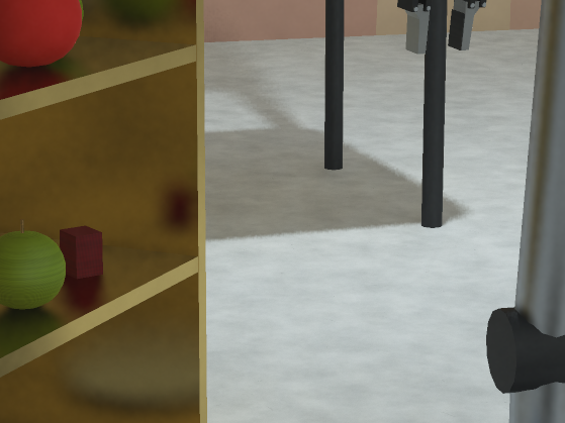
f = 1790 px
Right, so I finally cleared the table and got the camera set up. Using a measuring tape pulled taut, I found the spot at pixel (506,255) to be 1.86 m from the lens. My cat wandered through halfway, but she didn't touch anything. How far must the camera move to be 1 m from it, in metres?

0.86 m

